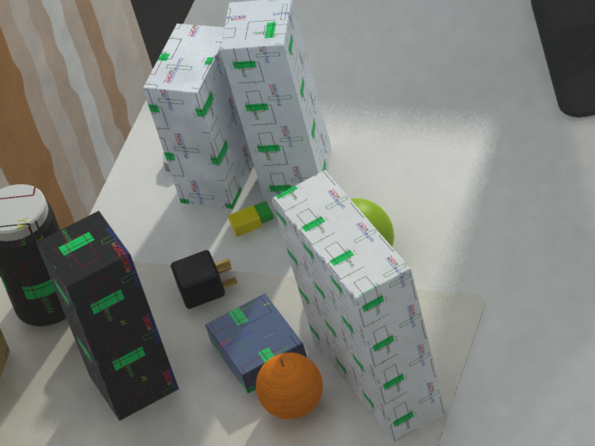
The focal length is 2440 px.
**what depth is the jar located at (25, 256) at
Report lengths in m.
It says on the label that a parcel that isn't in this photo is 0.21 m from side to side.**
2.45 m

